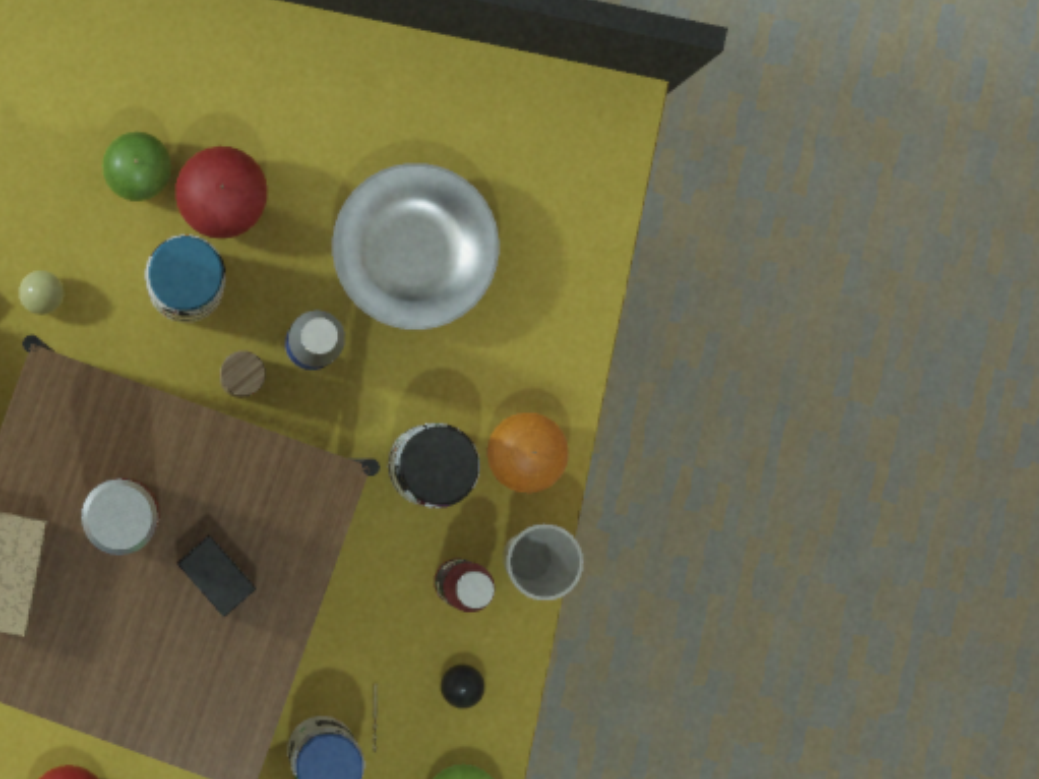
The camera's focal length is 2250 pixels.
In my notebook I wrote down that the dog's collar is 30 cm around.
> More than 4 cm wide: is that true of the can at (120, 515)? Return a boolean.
true
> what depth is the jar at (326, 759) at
approx. 189 cm
